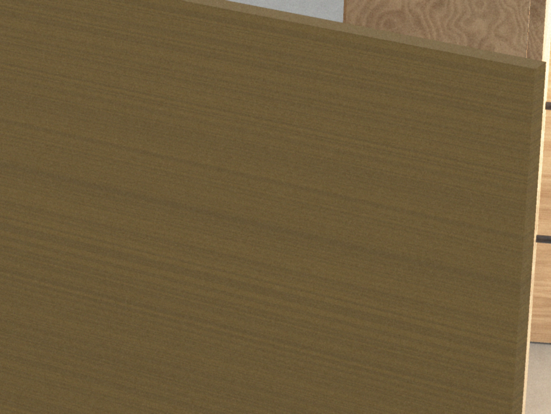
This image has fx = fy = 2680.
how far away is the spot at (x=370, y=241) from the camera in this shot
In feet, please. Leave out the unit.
6.8
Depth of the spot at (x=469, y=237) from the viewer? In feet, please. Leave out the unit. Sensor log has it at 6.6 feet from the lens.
6.6
